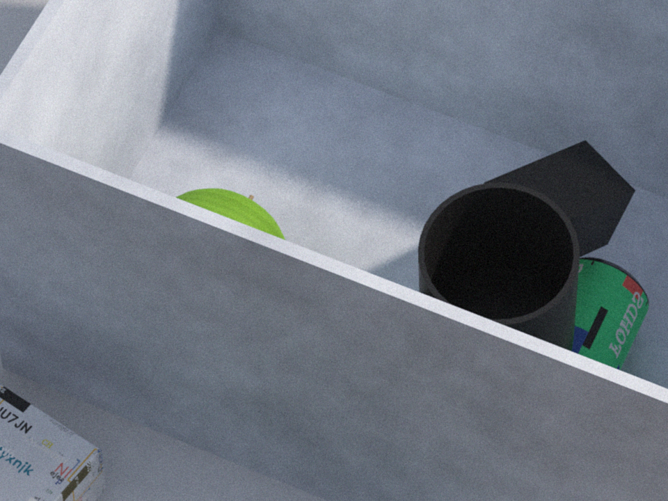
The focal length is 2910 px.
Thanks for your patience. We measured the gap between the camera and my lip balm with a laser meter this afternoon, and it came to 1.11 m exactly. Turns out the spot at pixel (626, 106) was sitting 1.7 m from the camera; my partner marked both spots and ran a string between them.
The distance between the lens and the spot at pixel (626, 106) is 1.7 m.
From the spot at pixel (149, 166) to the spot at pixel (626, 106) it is 0.29 m.
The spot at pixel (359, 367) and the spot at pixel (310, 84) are 0.33 m apart.
